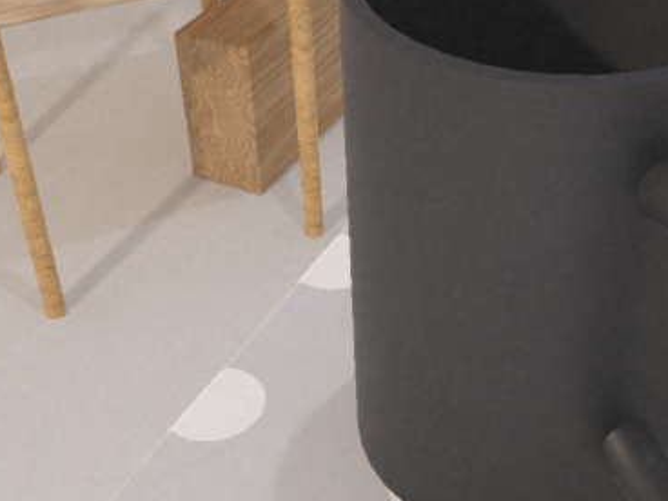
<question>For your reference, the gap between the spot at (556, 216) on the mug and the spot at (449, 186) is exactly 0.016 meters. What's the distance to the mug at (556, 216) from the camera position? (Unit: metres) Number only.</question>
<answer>0.165</answer>
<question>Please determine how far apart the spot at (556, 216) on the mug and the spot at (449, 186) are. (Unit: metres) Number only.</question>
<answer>0.016</answer>
